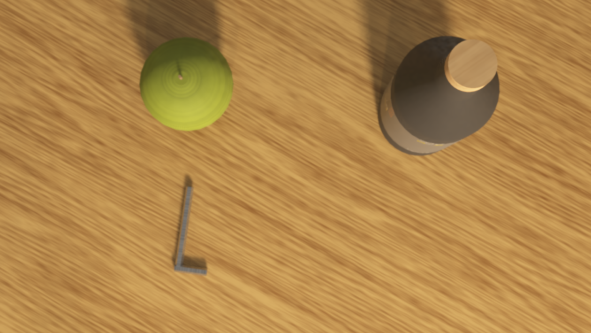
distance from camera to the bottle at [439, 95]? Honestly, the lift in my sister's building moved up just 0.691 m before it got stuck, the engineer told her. Approx. 0.679 m.
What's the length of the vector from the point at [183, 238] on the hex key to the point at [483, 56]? Approx. 0.386 m.
